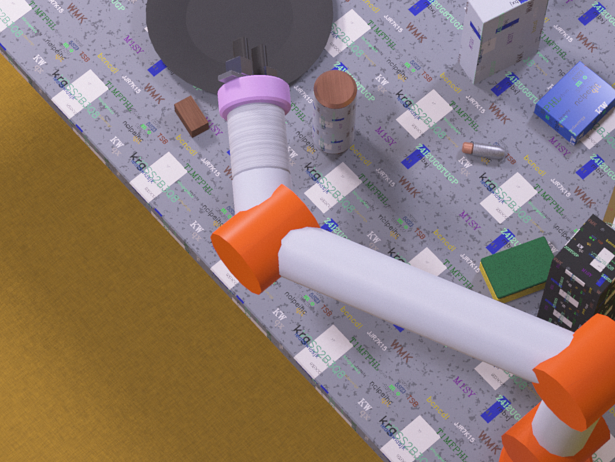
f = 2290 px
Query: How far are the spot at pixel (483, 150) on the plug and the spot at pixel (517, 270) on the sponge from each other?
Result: 0.17 m
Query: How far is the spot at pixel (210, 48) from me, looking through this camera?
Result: 2.94 m
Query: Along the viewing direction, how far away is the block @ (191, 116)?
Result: 2.89 m
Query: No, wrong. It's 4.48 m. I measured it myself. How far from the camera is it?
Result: 4.48 m
